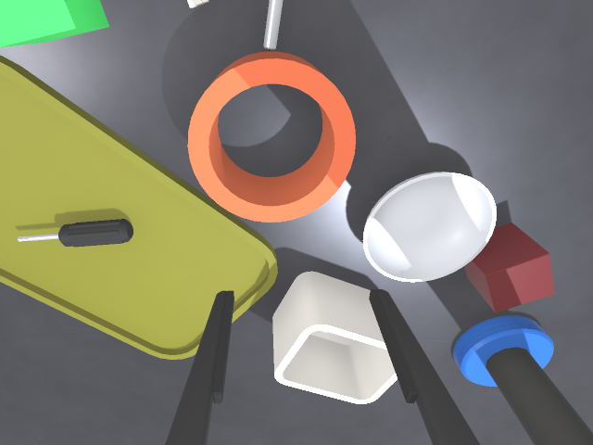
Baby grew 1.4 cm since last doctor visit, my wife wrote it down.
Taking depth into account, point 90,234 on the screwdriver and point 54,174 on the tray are 5 cm apart.
